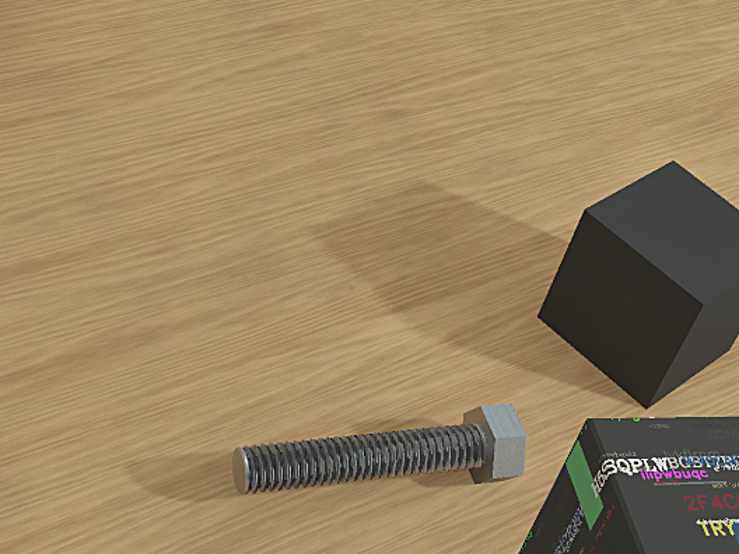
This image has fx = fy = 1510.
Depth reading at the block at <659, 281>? ~0.538 meters
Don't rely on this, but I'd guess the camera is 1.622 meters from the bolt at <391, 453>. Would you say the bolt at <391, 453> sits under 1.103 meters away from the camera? Yes
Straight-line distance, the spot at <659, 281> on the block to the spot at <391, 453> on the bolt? ~0.119 meters
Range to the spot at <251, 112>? ~0.639 meters
